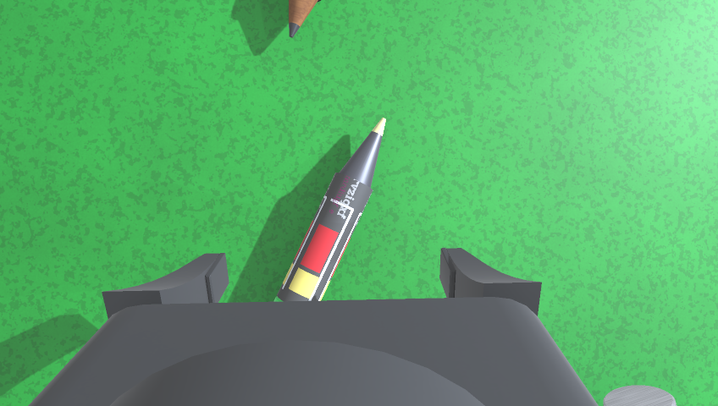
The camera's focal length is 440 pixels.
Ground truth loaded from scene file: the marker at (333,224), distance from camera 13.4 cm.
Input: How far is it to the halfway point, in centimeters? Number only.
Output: 6.7
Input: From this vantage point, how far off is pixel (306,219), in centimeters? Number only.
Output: 14.7
